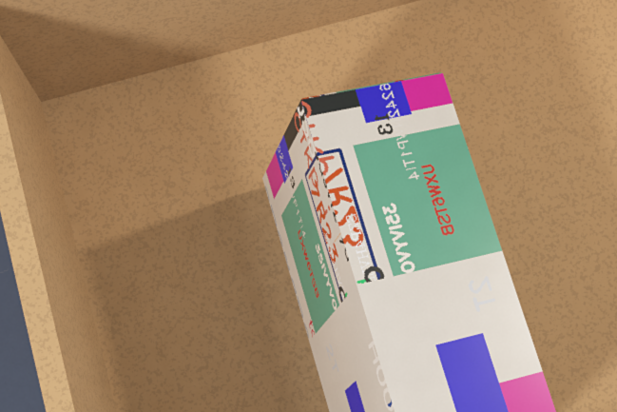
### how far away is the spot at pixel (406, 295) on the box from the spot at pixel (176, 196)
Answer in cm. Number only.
16

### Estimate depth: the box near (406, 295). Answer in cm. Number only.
53

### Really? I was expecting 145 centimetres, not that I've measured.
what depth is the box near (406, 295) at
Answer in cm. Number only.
53

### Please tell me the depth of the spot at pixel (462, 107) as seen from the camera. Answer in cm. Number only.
65

